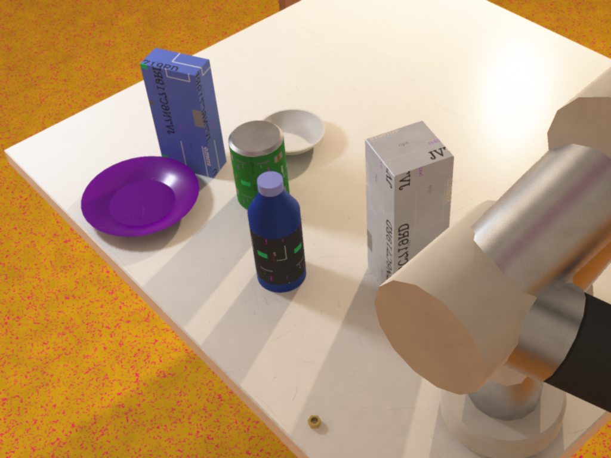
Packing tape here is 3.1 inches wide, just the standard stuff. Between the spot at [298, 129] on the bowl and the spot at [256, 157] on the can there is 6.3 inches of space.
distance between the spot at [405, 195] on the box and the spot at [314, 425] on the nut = 8.1 inches.
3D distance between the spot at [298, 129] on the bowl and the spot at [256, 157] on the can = 6.3 inches.
